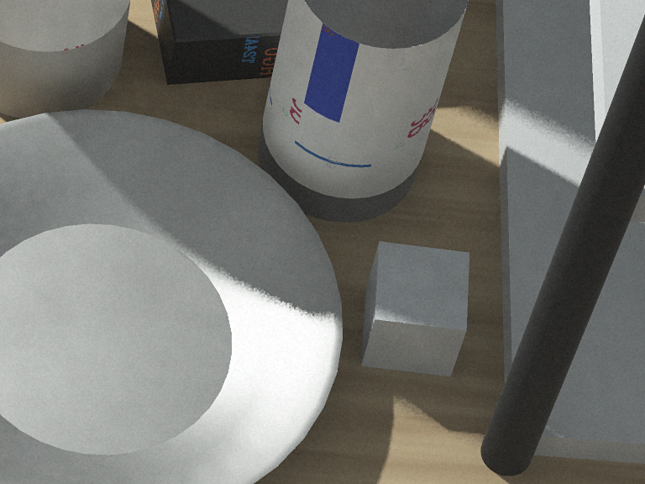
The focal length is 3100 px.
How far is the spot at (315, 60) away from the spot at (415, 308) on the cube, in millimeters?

approx. 87 millimeters

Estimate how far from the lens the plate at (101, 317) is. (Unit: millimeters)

approx. 1016 millimeters

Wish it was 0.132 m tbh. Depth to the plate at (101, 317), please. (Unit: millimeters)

approx. 1016 millimeters

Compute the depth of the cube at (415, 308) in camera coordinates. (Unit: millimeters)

approx. 1004 millimeters

